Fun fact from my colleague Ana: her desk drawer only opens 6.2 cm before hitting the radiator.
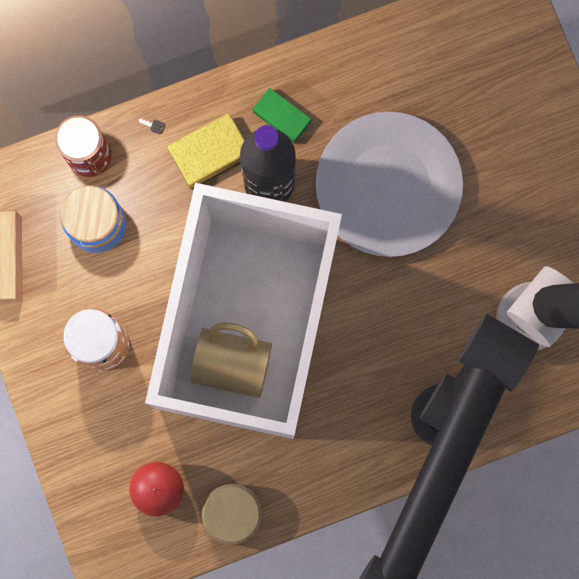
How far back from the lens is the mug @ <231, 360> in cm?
208

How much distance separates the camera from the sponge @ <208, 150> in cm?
217

